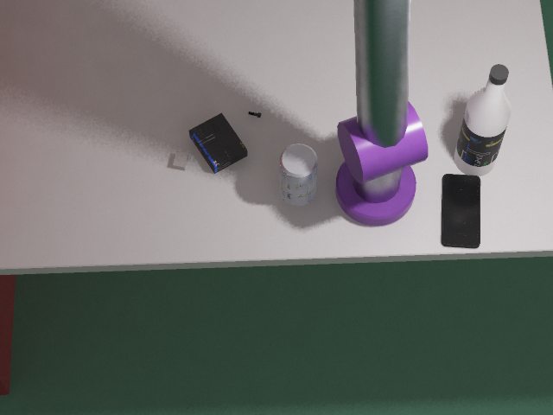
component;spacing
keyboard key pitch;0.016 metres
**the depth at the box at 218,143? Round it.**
approx. 2.4 metres

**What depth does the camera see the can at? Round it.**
approx. 2.3 metres

